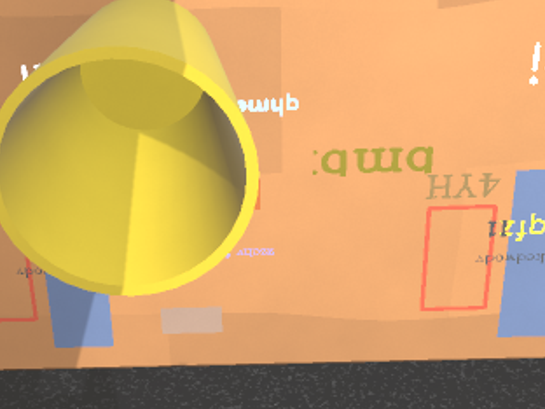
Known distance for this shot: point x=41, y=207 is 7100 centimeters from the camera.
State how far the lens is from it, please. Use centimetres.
7100 centimeters can't be right. It looks like about 24.5 centimeters.
